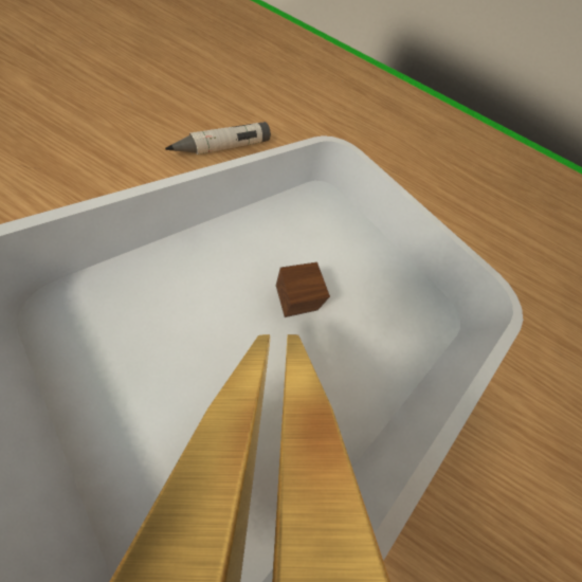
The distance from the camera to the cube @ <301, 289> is 14cm.
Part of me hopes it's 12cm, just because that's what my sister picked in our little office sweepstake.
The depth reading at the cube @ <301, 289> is 14cm.
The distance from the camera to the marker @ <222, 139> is 21cm.
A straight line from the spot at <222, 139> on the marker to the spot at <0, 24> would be 32cm long.
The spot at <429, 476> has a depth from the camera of 9cm.
